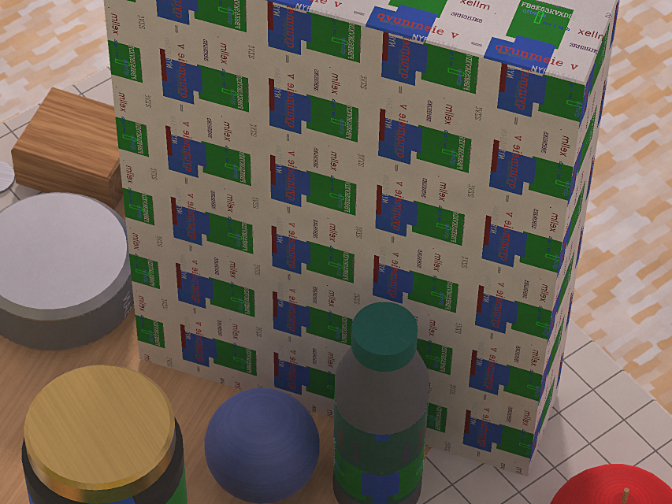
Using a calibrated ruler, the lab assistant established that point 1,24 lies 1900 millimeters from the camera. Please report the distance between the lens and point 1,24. 1900 millimeters
